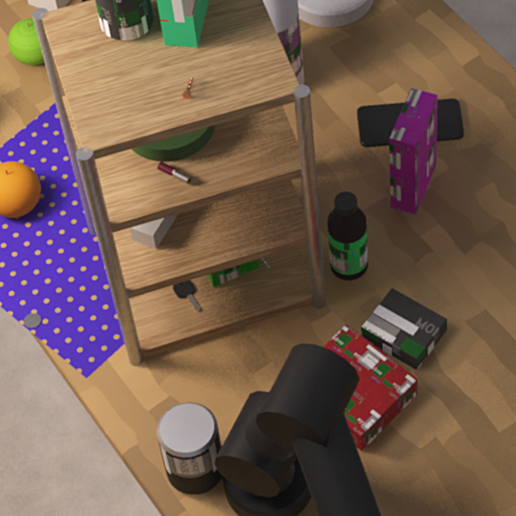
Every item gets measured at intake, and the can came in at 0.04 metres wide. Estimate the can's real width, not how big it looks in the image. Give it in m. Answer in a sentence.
The can measures 0.04 metres across.
